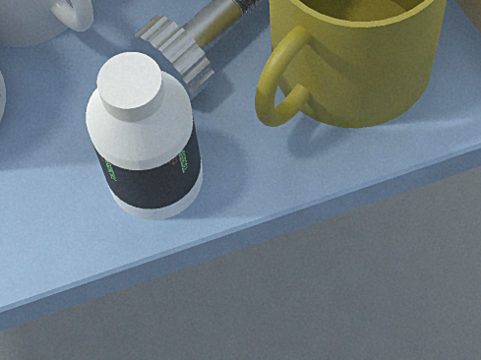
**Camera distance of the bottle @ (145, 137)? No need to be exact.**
about 52 cm

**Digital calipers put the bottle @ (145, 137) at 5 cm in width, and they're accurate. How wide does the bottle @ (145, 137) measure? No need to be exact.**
5 cm

